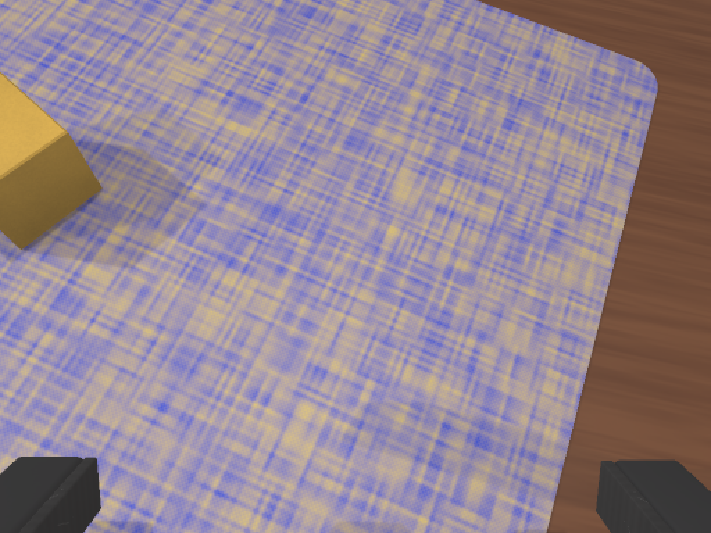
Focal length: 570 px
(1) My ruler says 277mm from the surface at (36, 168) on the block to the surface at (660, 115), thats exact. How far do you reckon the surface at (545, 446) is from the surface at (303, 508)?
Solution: 90mm
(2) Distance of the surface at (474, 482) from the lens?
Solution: 201mm
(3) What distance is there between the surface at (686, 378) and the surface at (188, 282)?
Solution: 201mm
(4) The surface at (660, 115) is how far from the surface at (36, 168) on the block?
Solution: 277mm
